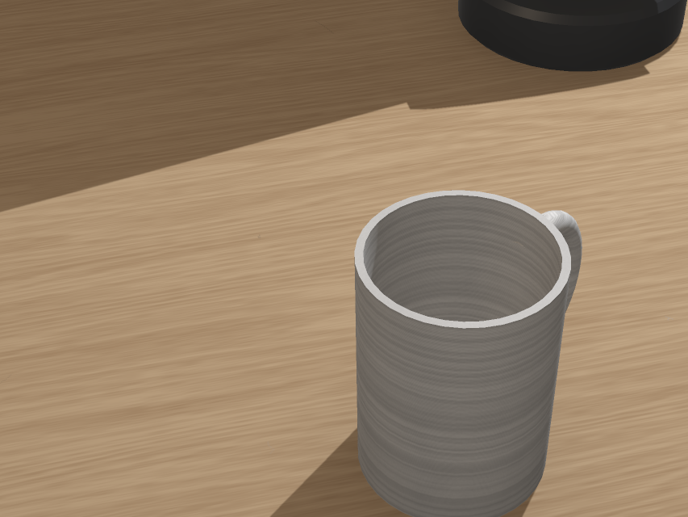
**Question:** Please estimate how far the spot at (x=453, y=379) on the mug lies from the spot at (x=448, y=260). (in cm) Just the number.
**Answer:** 7

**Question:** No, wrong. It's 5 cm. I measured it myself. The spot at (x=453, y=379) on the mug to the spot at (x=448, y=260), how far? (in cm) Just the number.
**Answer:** 5

